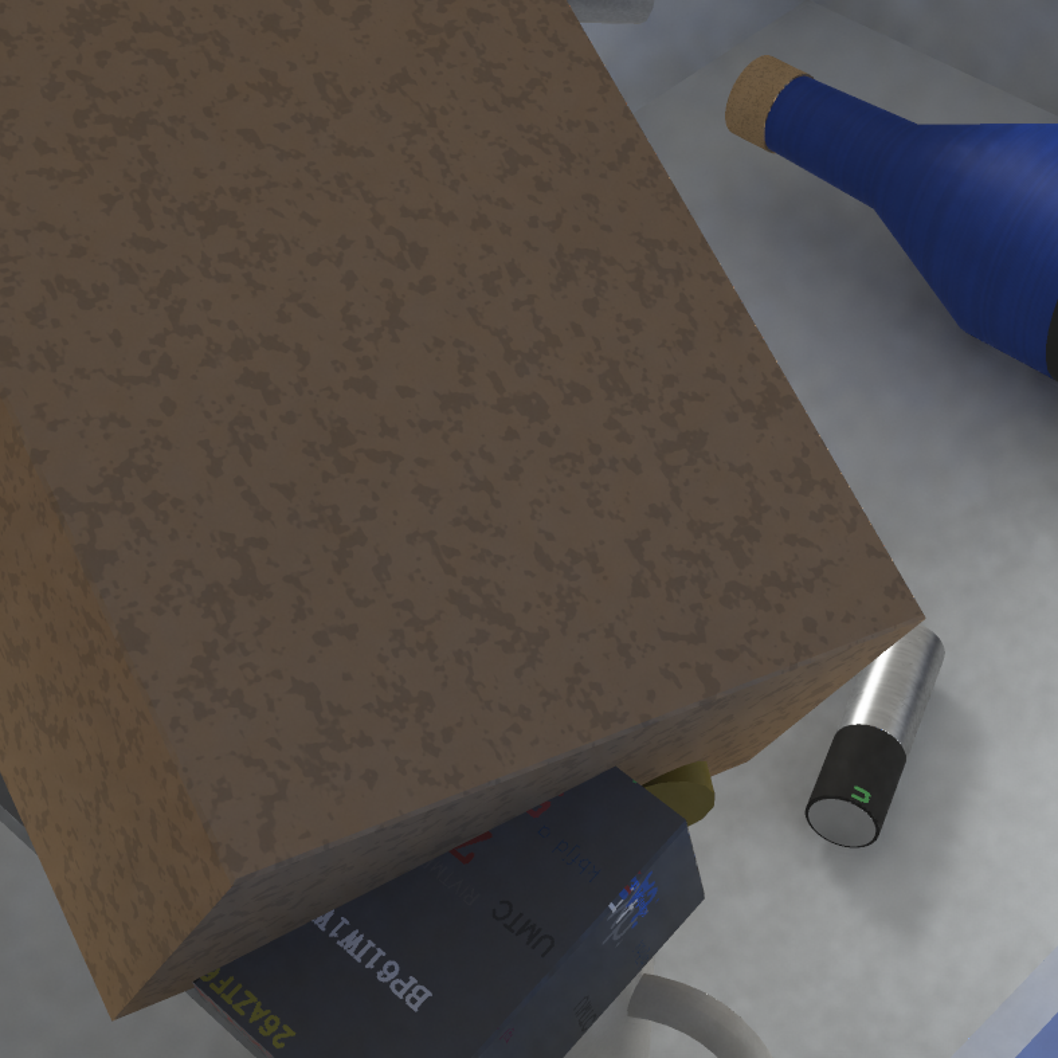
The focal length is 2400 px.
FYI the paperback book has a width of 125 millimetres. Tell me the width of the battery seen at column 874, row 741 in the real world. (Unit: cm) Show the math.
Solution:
Depth ~ 66.4 cm
Edge pixels: (841, 720), (910, 746)
Span in the image = sqrt((910 - 841)**2 + (746 - 720)**2) = 74 px
Real span = depth * span in the image / focal length = 66.4 * 74 / 2400 = 2.0 cm
